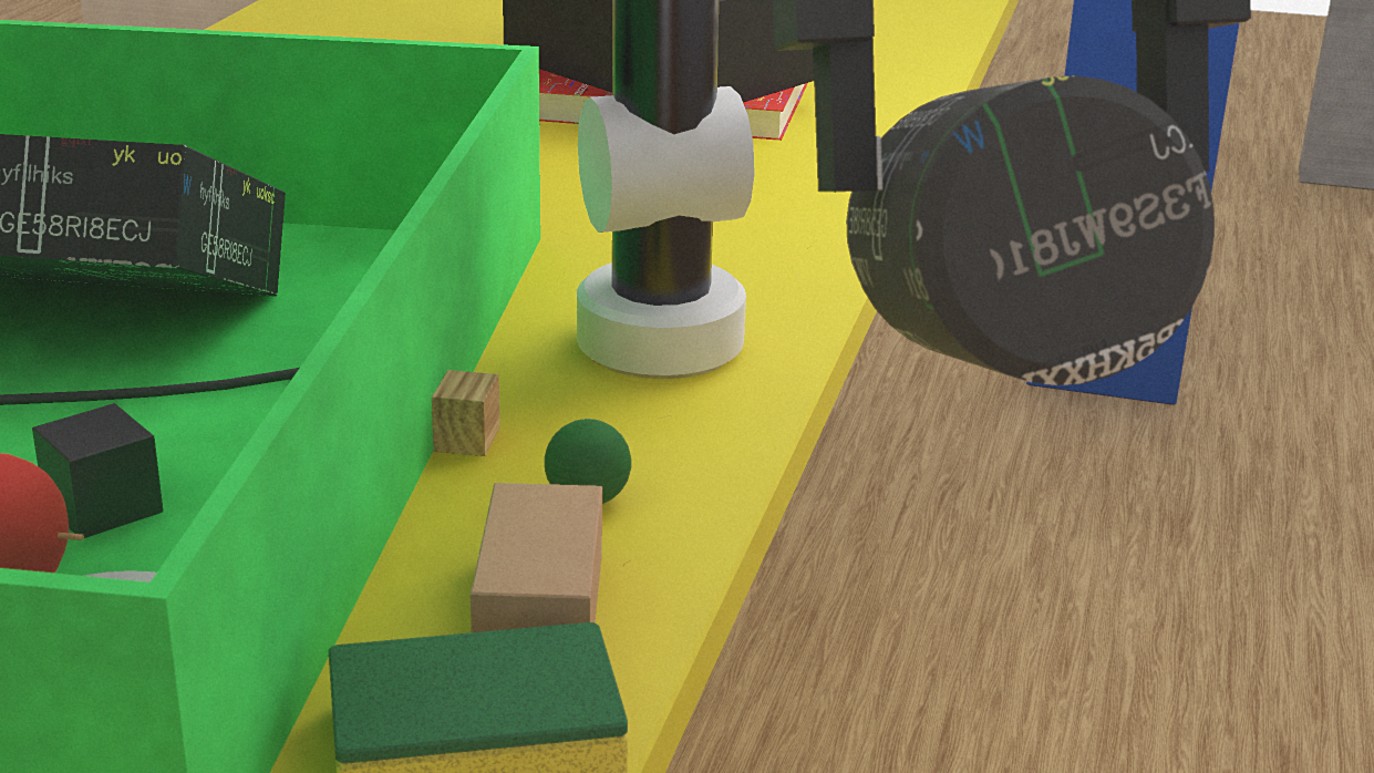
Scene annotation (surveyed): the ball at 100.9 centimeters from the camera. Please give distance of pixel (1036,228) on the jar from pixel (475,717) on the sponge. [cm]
About 32.4 centimeters.
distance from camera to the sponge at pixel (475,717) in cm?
About 80.8 centimeters.
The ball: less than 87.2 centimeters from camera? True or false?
False.
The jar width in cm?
About 14.2 centimeters.
